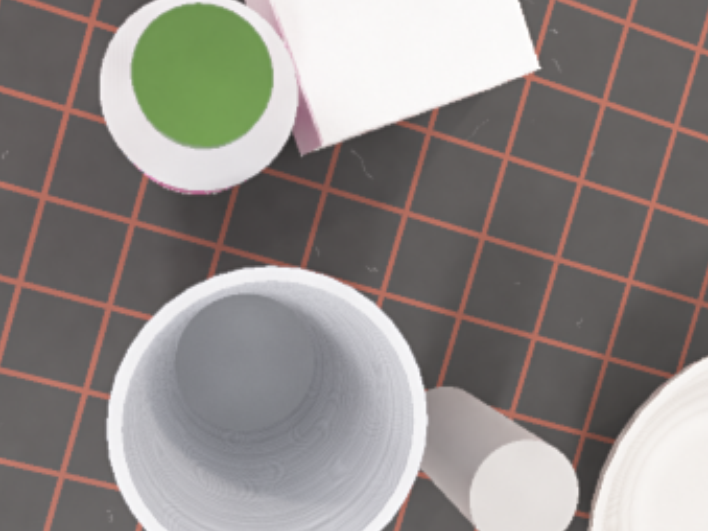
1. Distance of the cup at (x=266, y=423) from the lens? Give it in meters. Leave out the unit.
0.334
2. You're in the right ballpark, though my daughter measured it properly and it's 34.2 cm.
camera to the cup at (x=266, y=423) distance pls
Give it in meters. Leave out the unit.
0.342
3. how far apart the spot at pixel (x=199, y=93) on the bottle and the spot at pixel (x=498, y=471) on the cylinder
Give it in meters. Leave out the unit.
0.123
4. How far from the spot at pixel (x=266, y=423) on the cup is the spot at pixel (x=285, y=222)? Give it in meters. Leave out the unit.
0.066
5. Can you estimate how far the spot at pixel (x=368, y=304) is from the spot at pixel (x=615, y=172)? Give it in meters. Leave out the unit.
0.155
